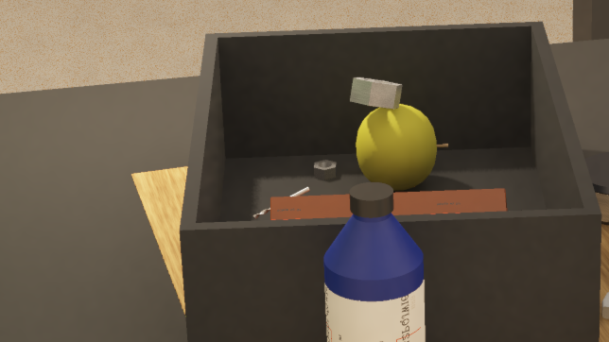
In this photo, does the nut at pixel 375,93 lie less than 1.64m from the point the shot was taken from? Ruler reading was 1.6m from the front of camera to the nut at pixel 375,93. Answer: Yep
